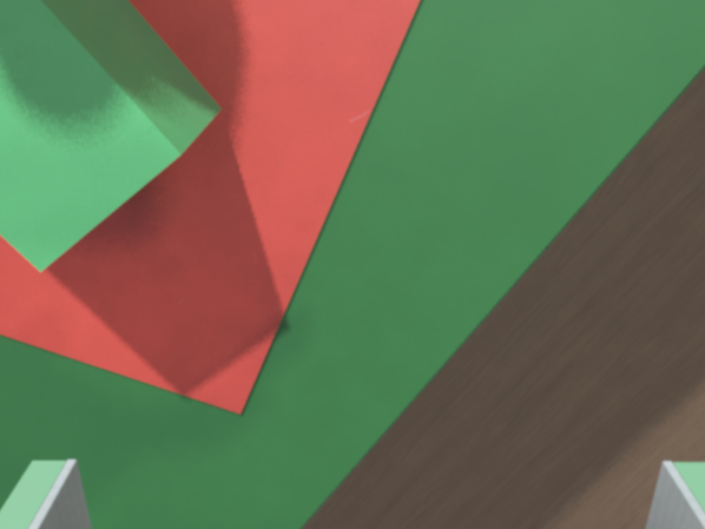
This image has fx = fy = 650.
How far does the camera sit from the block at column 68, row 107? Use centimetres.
16.9 centimetres
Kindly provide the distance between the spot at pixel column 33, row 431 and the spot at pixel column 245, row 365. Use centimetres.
10.5 centimetres
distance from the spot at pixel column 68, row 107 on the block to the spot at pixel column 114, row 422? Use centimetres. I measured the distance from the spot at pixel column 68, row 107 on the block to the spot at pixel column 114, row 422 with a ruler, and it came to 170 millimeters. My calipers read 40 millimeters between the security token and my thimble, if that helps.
17 centimetres
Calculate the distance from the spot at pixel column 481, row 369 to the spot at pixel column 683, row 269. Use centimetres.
32.6 centimetres
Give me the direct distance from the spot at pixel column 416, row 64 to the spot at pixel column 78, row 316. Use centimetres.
16.9 centimetres
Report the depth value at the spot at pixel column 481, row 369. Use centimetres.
101 centimetres
